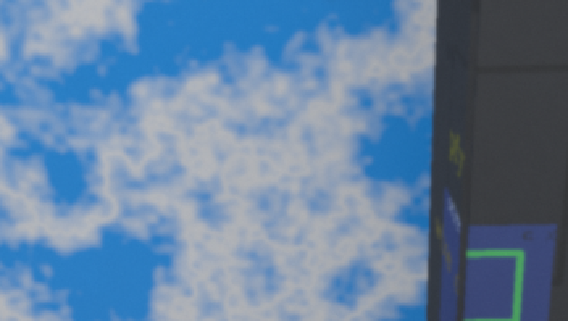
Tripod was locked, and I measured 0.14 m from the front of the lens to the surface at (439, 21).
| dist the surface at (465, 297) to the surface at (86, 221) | 0.072 m |
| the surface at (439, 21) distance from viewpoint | 0.14 m |
